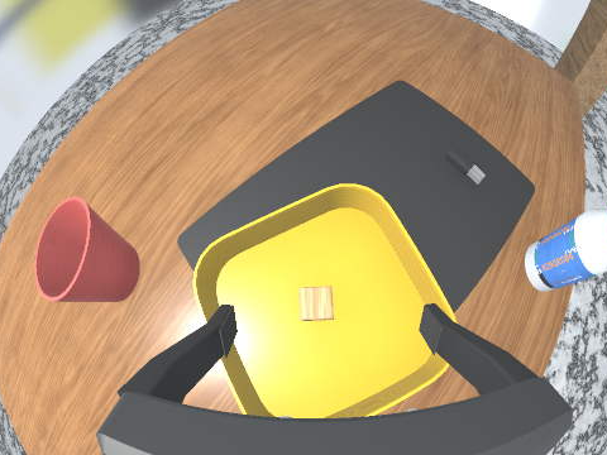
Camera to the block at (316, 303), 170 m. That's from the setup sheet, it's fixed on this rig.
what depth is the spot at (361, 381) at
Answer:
165mm
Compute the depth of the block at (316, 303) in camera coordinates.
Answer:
170 m can't be right. It looks like about 169mm.
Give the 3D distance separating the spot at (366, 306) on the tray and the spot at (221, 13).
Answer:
613mm
